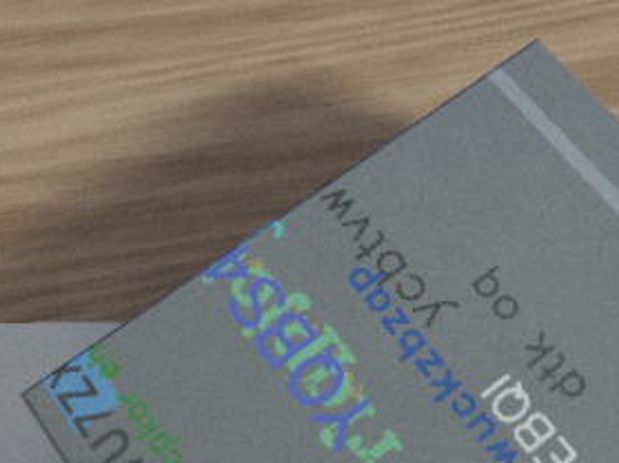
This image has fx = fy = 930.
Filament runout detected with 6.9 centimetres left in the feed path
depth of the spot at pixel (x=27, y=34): 21 centimetres
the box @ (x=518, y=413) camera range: 14 centimetres
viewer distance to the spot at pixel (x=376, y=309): 14 centimetres
